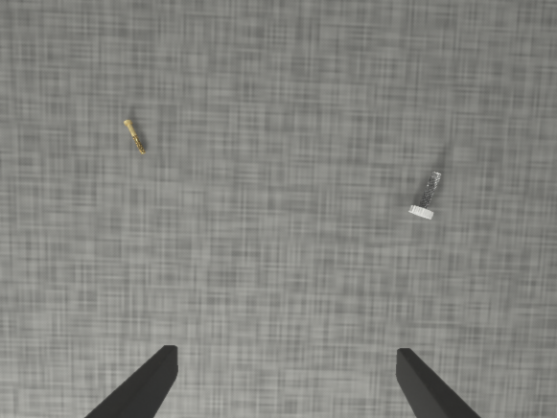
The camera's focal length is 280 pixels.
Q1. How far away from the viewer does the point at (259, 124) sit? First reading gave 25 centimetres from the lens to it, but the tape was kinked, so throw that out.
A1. 24.5 centimetres

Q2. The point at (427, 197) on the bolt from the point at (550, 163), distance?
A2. 12.1 centimetres

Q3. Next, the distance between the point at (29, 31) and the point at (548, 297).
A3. 51.2 centimetres

